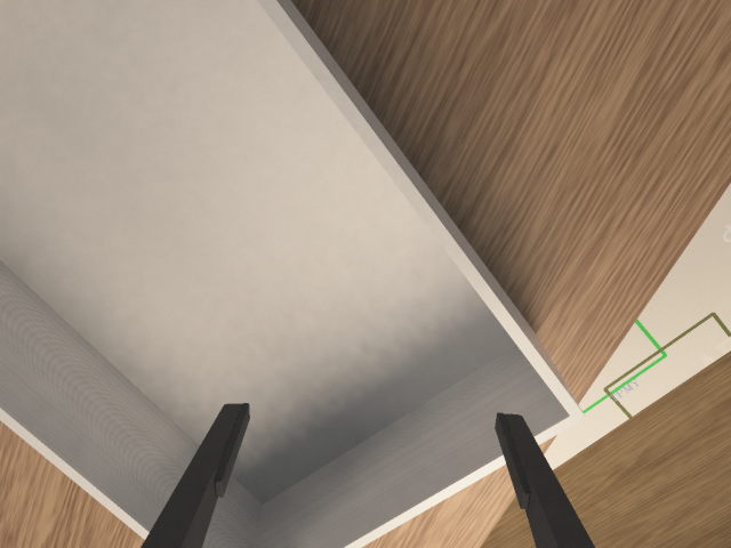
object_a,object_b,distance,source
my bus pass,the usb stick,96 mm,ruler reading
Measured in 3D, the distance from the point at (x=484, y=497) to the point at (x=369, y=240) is 170 mm.
